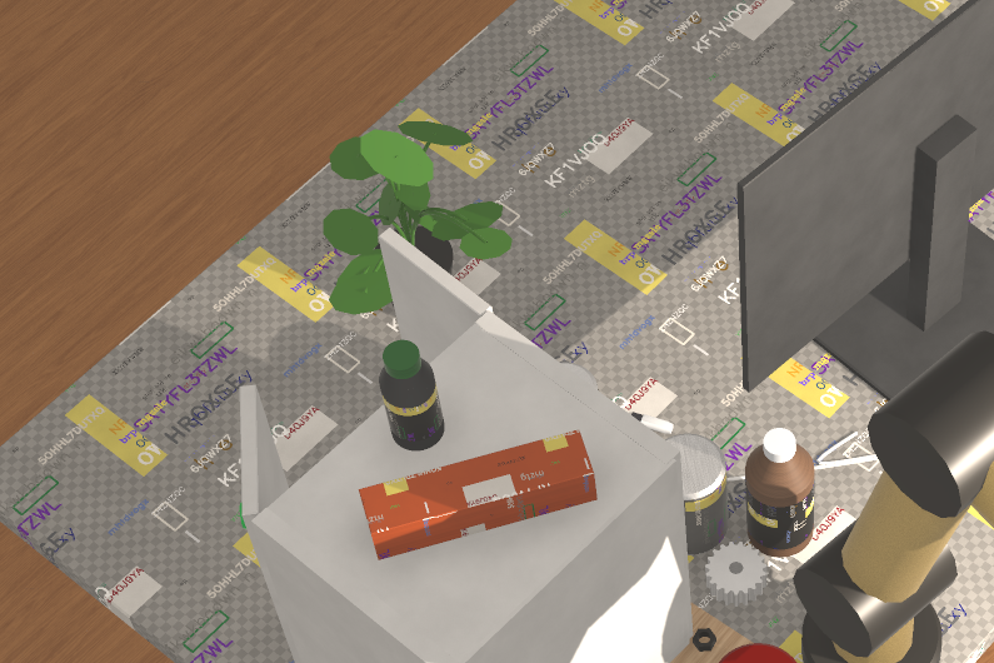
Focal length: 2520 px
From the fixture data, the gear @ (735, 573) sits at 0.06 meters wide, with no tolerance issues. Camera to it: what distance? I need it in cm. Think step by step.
True size = 6.0 cm (your figure)
Edge pixels: (707, 576), (765, 571)
Size in the image = √((765 - 707)² + (576 - 571)²) = 58 px
Distance from the camera = focal length × true size / size in the image = 2520 × 6.0 / 58 = 260.7 cm
